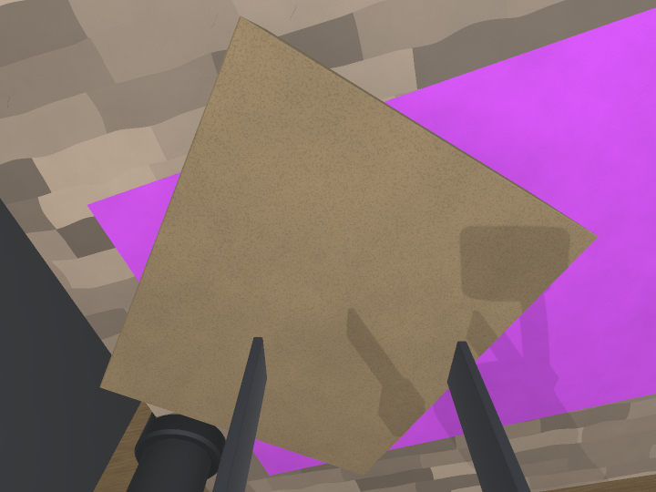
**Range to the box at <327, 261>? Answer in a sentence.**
Seen from the camera, the box at <327, 261> lies at a depth of 20.6 cm.

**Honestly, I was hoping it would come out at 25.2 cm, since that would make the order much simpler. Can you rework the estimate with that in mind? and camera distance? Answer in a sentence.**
Seen from the camera, the box at <327, 261> lies at a depth of 20.6 cm.

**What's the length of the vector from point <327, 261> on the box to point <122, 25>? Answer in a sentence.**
Going straight from point <327, 261> on the box to point <122, 25> covers 18.7 cm.

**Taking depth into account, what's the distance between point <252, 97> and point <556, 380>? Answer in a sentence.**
Taking depth into account, point <252, 97> and point <556, 380> are 37.8 cm apart.

